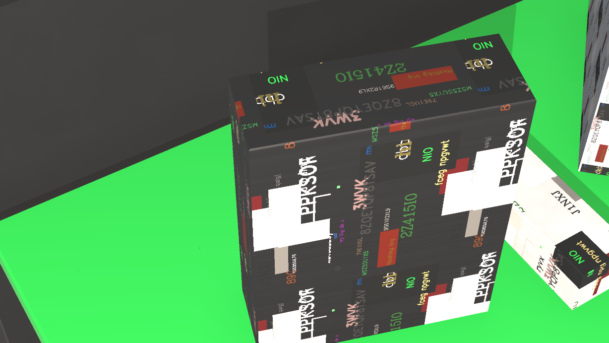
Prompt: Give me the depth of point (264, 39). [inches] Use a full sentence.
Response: The z-distance from the camera to point (264, 39) is 33.6 in.

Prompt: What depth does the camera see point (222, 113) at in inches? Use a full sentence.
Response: The distance from the camera to point (222, 113) is 34.9 in.

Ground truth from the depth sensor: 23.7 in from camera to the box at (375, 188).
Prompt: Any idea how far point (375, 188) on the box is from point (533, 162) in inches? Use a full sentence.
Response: Taking depth into account, point (375, 188) on the box and point (533, 162) are 8.3 in apart.

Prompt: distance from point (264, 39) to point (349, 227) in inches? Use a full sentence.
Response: From point (264, 39) to point (349, 227) it is 10.9 in.

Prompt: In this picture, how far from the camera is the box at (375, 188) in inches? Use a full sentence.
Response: Relative to the camera, the box at (375, 188) sits at a depth of 23.7 in.

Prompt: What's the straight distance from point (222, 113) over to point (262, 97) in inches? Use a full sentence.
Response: The 3D distance between point (222, 113) and point (262, 97) comes to 12.2 in.

